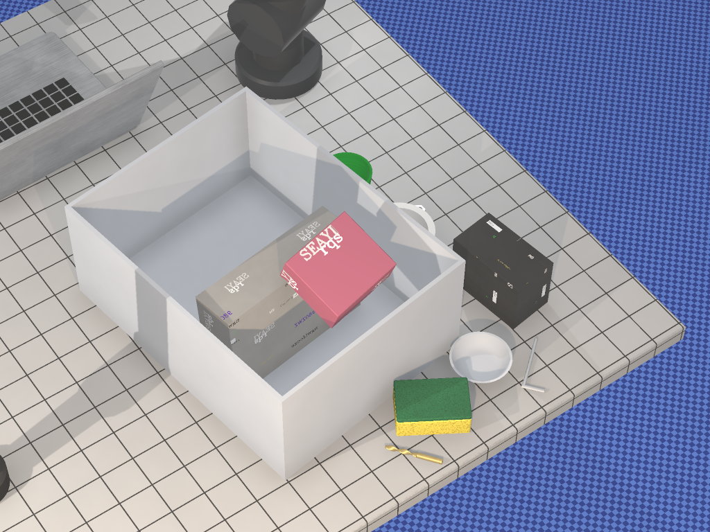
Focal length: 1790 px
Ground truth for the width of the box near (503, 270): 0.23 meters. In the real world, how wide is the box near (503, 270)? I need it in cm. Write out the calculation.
Actual size = 23.0 cm (as stated)
There's nothing to calculate: the width is 23.0 cm.
